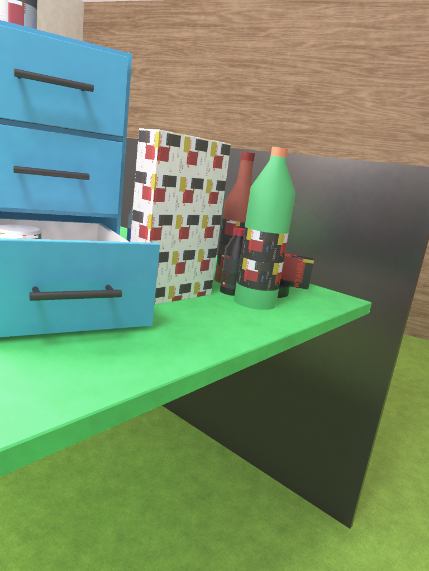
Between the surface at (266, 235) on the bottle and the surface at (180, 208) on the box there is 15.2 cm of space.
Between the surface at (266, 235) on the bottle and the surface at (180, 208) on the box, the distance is 15.2 cm.
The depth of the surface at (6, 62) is 59 cm.
